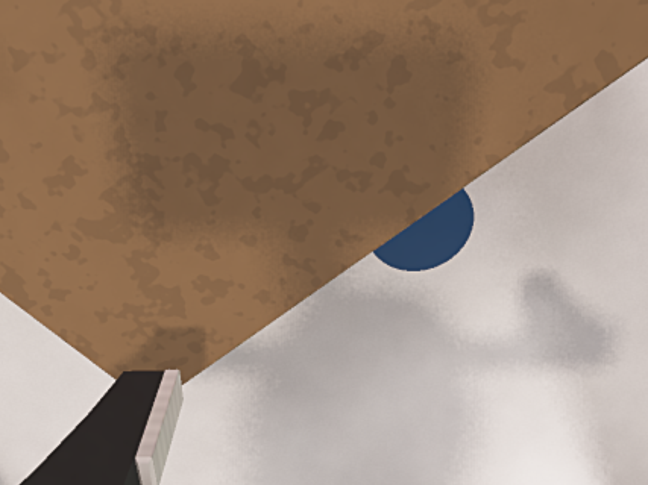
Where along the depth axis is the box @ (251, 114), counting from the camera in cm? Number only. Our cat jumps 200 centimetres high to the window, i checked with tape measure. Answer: 9.7
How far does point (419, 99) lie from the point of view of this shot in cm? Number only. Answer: 9.7
